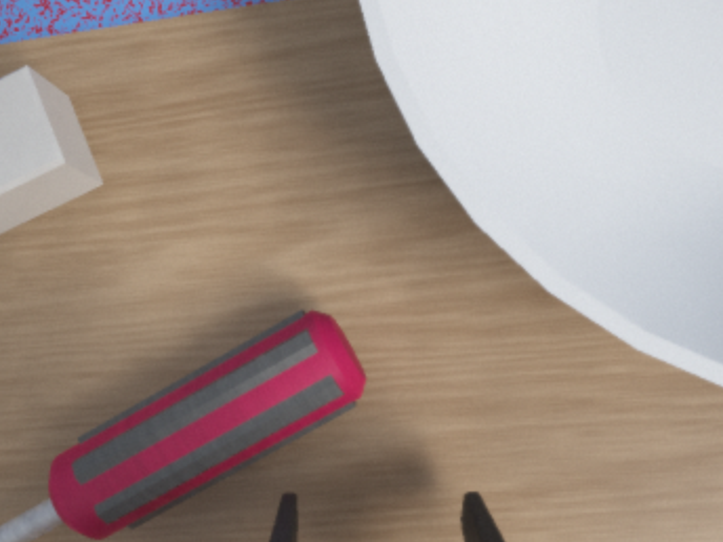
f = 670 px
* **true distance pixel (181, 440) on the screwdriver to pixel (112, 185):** 74mm.
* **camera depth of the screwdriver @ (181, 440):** 142mm.
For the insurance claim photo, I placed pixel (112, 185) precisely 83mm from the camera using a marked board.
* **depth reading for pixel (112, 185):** 83mm.
